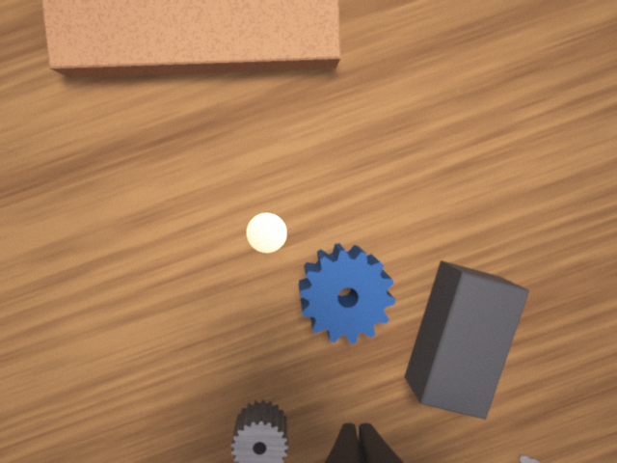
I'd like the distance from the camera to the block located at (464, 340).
The distance between the lens and the block located at (464, 340) is 220 millimeters.
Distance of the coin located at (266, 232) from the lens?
Measured from the camera, the coin located at (266, 232) is 239 millimeters away.
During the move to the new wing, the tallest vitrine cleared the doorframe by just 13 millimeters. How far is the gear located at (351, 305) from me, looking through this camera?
The gear located at (351, 305) has a depth from the camera of 227 millimeters.
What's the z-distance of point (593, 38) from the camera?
Measured from the camera, point (593, 38) is 237 millimeters away.
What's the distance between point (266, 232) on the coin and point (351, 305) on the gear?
Point (266, 232) on the coin and point (351, 305) on the gear are 58 millimeters apart.
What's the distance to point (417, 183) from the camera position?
The camera is separated from point (417, 183) by 242 millimeters.
